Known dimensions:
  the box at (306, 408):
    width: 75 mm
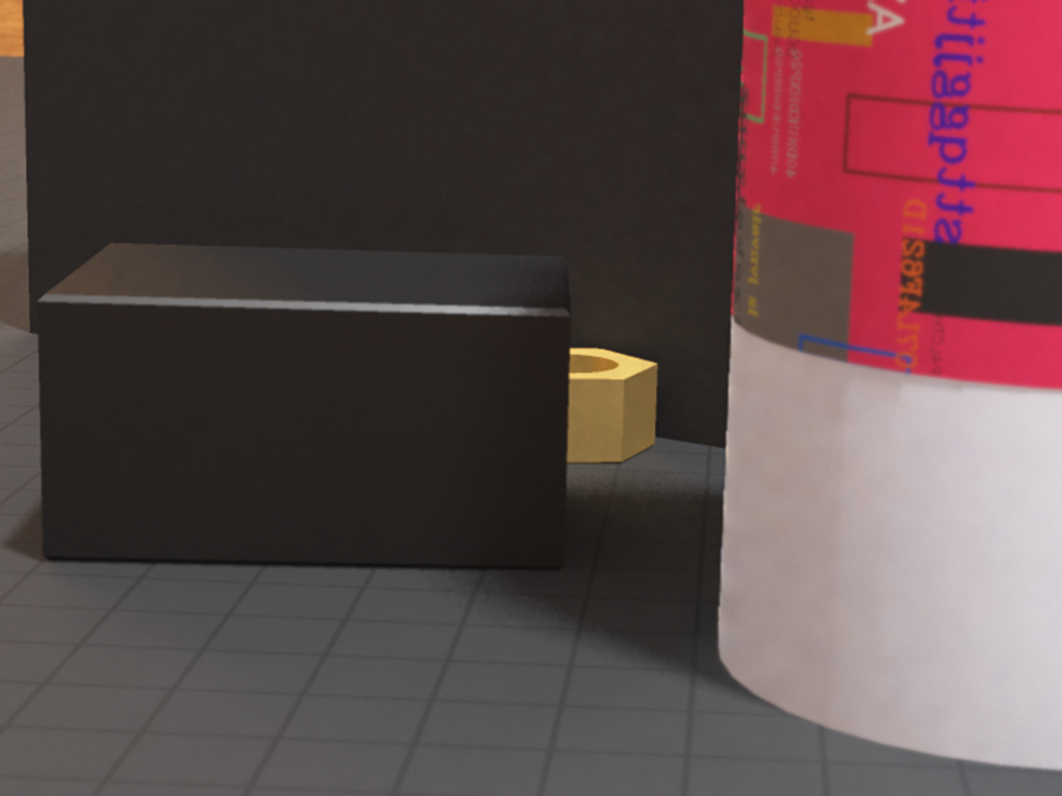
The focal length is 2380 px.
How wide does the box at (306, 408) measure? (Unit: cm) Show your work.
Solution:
True size = 7.5 cm, as given
No estimate is needed, so the answer is 7.5 cm.
